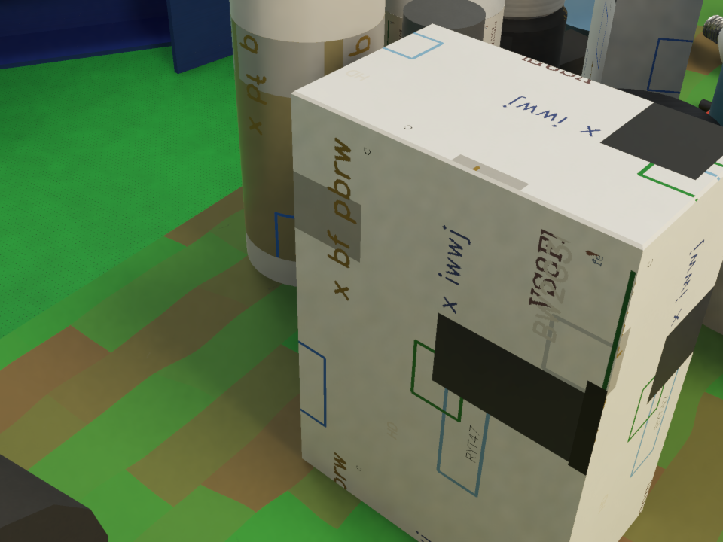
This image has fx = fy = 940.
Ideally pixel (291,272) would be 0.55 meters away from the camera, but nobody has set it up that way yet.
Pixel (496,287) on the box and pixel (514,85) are 0.064 meters apart.
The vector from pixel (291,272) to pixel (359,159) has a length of 0.19 meters.
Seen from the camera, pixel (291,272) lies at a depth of 0.448 meters.
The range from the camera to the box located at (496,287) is 0.251 meters.
